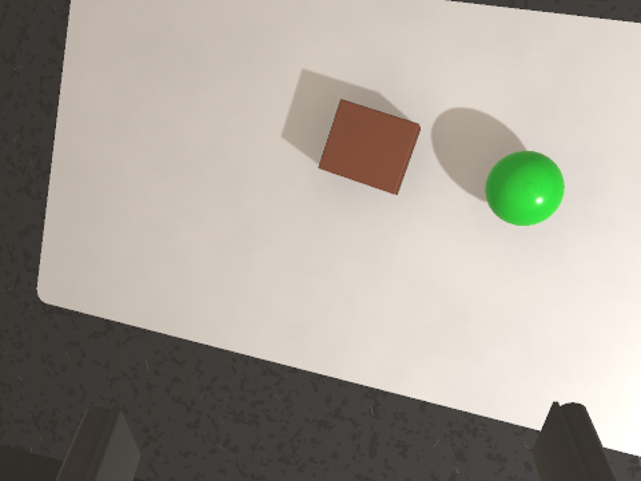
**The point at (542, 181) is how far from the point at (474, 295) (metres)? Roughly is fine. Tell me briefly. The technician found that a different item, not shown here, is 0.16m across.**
Straight-line distance, the point at (474, 295) to the point at (542, 181): 0.09m.

